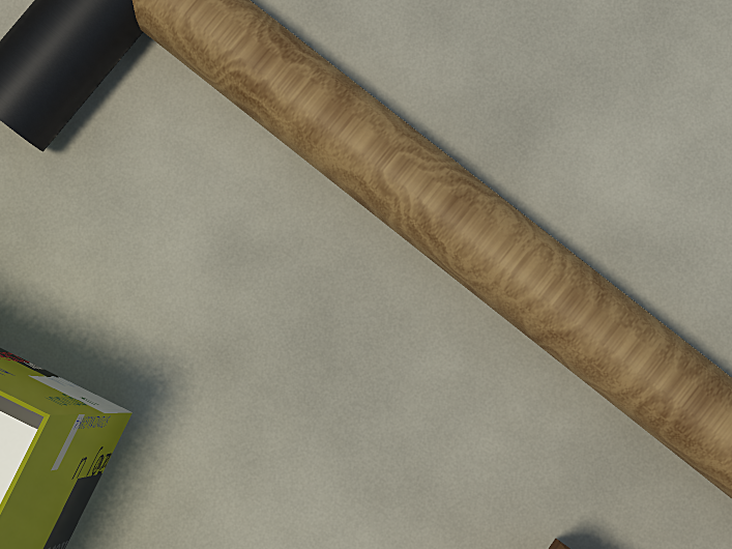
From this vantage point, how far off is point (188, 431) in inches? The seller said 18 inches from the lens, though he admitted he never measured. 13.5 inches.
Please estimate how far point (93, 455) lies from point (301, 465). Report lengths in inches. 2.2 inches.
